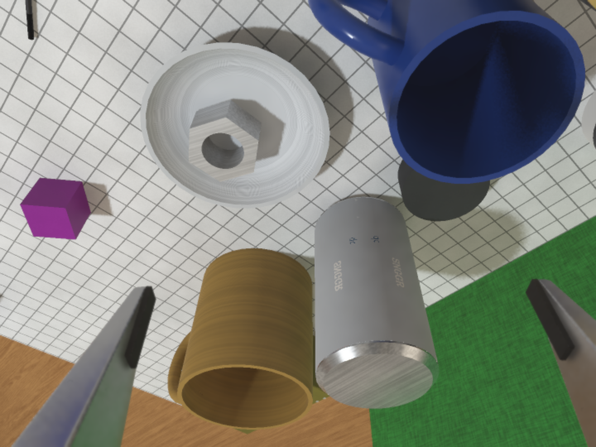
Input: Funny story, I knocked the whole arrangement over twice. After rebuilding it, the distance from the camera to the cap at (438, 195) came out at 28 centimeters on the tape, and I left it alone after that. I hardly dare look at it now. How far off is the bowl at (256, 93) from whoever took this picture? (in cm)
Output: 25.4
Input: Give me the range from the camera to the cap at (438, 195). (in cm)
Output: 28
